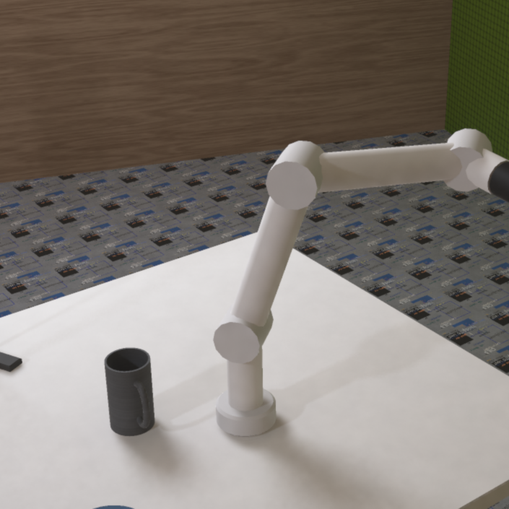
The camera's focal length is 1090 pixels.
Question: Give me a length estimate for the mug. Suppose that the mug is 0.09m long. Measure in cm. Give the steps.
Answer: Real size = 9.0 cm, as given
There's nothing to calculate: the length is 9.0 cm.
